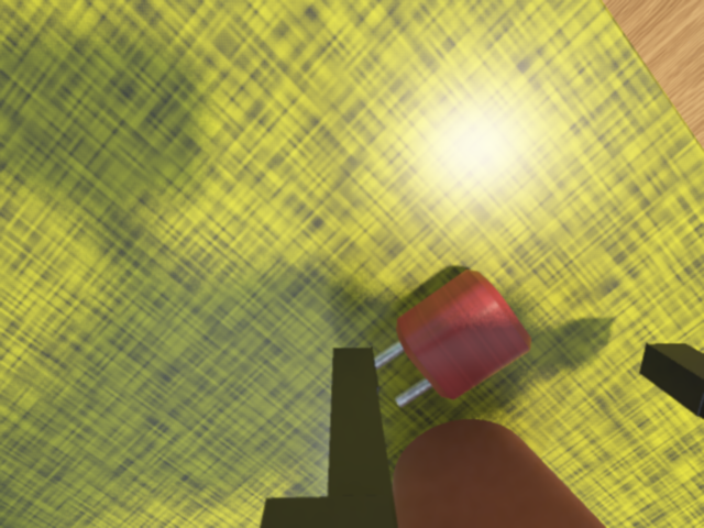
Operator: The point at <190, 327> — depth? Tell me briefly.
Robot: 154 mm.
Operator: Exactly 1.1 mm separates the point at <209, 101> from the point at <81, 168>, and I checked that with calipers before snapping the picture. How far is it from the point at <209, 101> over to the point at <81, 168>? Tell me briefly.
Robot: That 1.1 mm doesn't fit this picture. I'd estimate 51 mm.
